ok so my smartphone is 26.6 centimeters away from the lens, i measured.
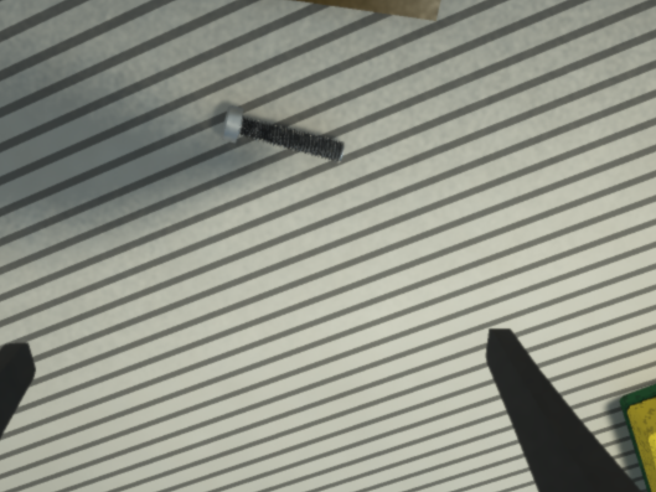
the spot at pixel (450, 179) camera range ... 21.9 centimeters
